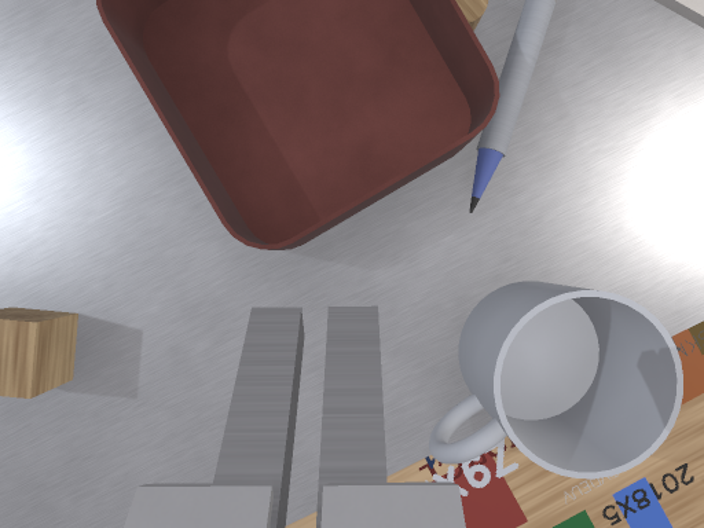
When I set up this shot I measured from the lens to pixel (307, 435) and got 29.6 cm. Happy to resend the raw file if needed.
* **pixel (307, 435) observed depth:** 29.6 cm
